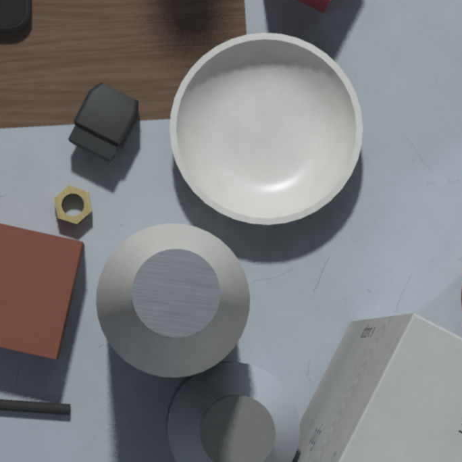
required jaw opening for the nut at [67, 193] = 1.6 cm
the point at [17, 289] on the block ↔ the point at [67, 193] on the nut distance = 5.3 cm
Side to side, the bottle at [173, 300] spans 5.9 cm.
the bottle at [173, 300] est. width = 5.9 cm
